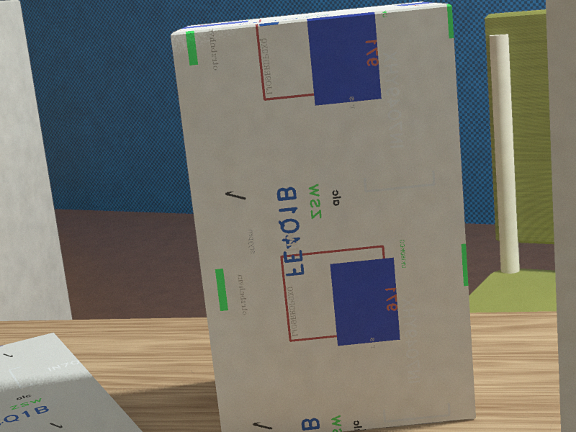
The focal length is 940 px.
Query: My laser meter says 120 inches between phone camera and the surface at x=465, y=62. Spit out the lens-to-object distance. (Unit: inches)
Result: 120 inches
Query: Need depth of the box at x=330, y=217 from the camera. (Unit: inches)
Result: 12.4 inches
